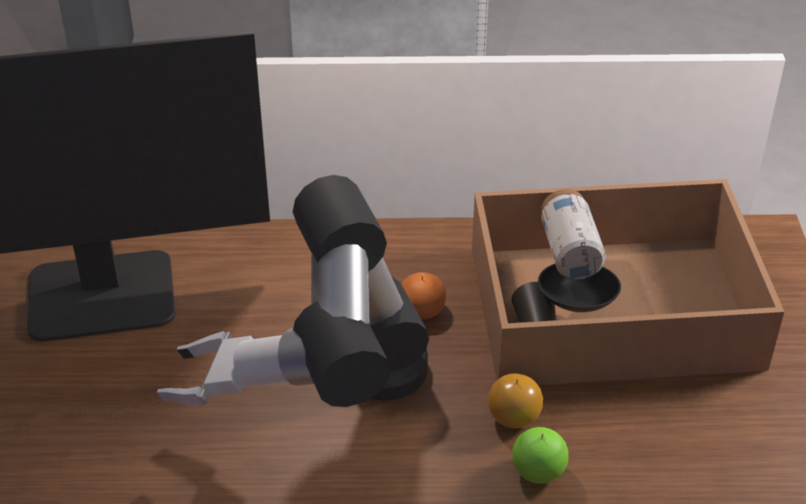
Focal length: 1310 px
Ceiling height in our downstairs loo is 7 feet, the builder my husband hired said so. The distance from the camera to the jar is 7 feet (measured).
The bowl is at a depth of 7 feet.
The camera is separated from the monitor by 7 feet.
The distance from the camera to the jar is 7 feet.
